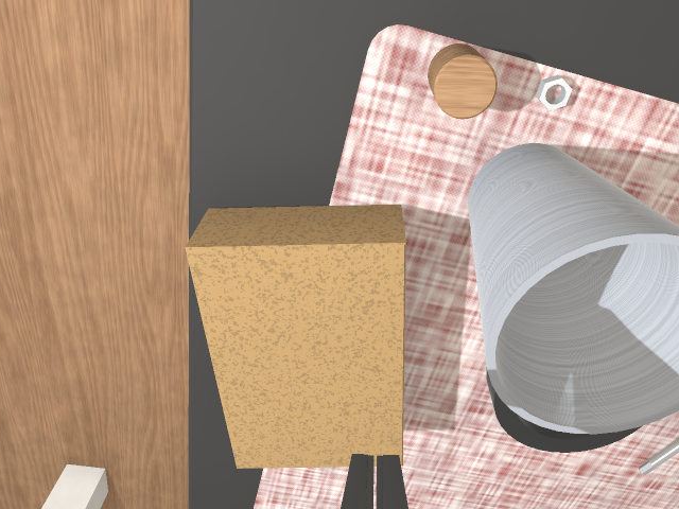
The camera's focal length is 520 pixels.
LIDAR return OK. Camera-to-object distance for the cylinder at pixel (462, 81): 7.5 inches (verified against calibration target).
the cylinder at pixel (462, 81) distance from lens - 7.5 inches.
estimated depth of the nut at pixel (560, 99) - 8.4 inches.
